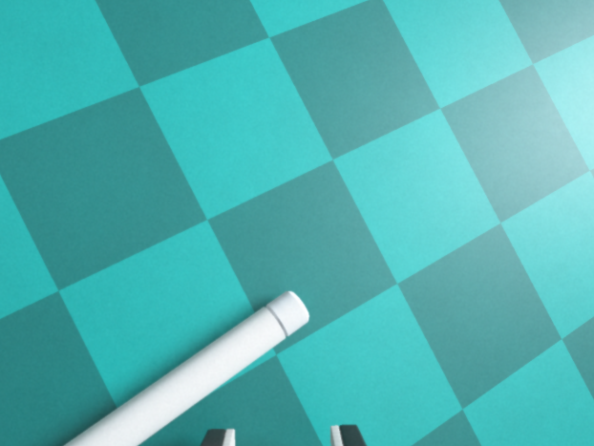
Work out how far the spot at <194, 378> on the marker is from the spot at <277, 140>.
7.7 cm
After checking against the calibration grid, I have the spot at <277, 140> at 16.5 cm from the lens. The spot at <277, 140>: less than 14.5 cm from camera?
no
